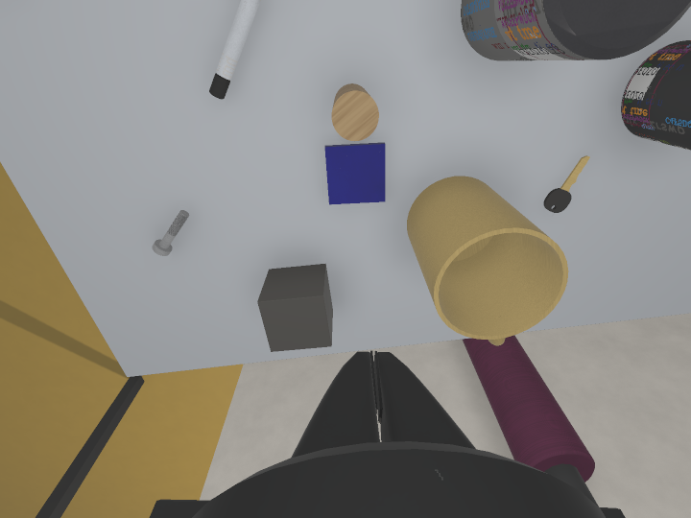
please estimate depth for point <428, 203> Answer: 28.2 centimetres
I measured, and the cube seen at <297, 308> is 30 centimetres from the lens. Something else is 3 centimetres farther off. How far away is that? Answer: 33 centimetres
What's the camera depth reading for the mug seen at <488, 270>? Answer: 30.6 centimetres
